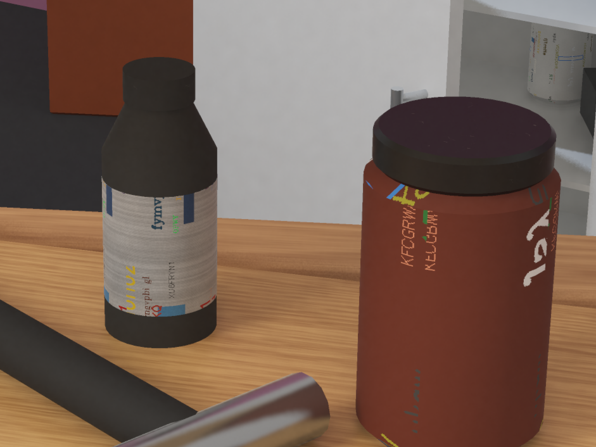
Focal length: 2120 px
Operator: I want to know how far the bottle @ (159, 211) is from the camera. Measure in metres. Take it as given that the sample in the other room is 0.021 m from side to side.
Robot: 0.876 m.
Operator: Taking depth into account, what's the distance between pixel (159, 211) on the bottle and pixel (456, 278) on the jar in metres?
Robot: My estimate is 0.153 m.
